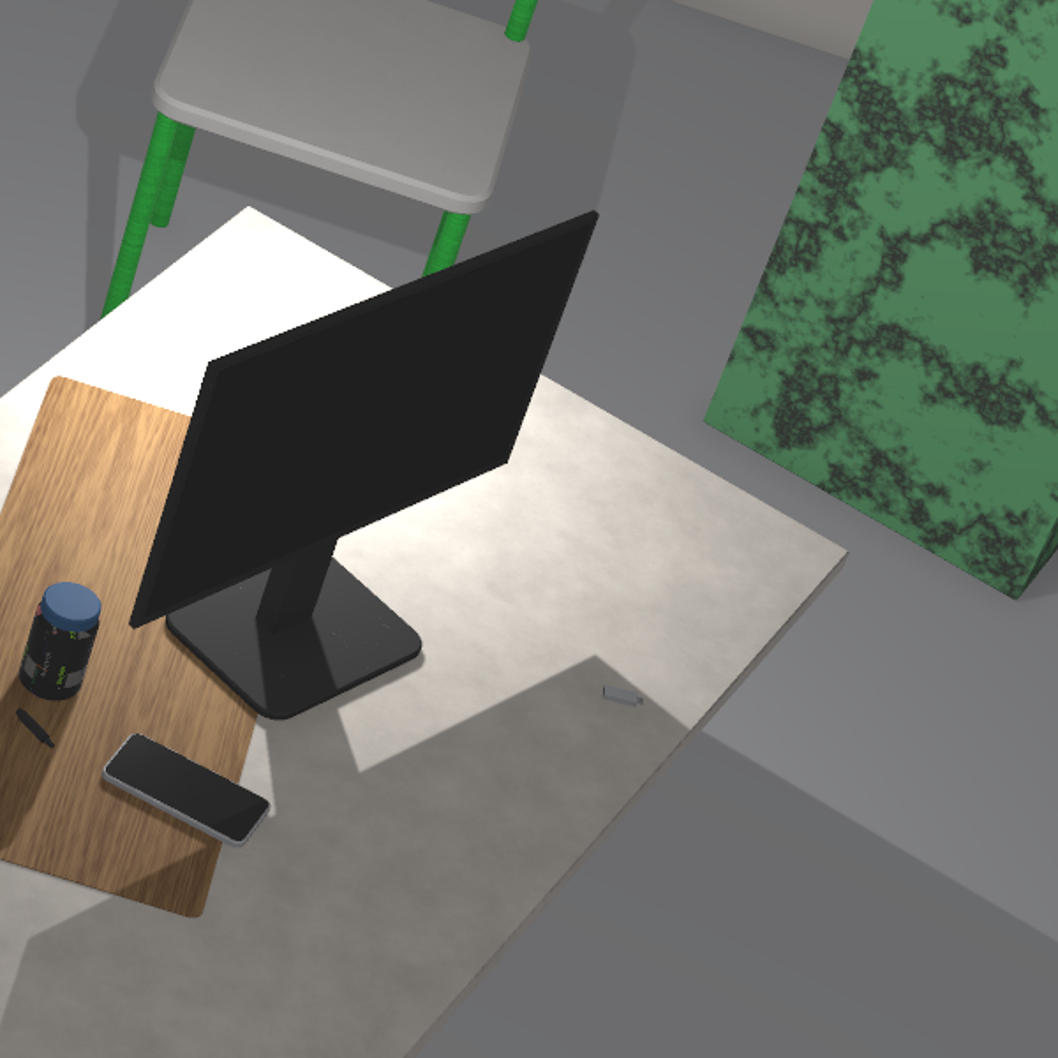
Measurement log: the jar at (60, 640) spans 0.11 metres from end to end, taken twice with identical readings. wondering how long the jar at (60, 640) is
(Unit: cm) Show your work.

Real size ≈ 11.0 cm, as given
No estimate is needed, so the answer is 11.0 cm.
